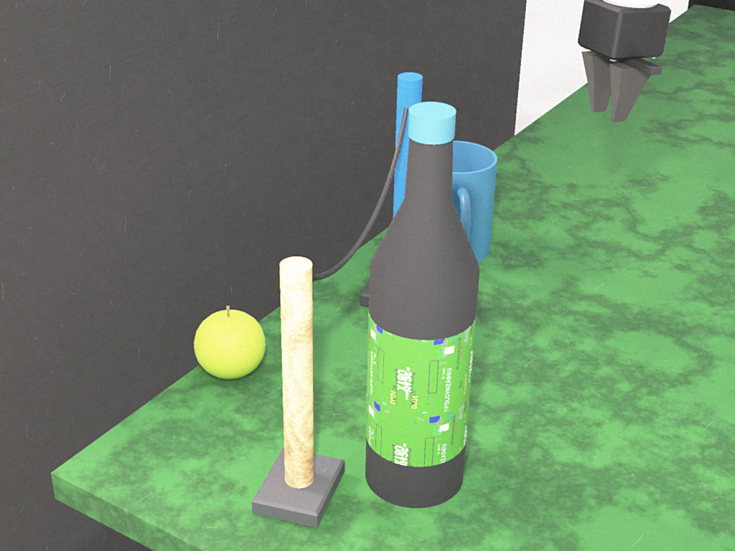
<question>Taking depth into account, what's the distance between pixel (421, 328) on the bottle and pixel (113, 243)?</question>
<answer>around 69.3 centimetres</answer>
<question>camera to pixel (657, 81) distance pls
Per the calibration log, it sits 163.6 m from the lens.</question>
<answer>Roughly 163.6 centimetres. The 163.6 m figure must have the wrong number or unit.</answer>
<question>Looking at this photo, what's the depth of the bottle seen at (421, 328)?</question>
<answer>around 75.3 centimetres</answer>
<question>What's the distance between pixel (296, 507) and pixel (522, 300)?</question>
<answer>around 37.7 centimetres</answer>
